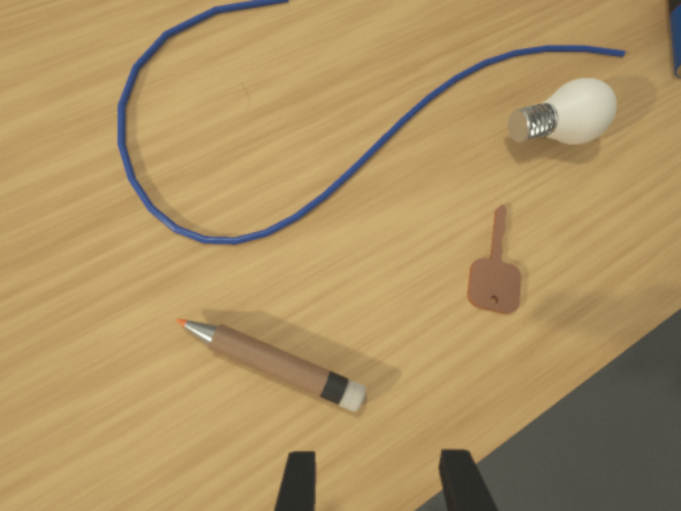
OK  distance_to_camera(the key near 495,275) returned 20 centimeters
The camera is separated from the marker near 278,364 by 16.7 centimeters.
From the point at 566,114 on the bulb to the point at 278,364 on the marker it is 17.9 centimeters.
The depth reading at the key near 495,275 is 20 centimeters.
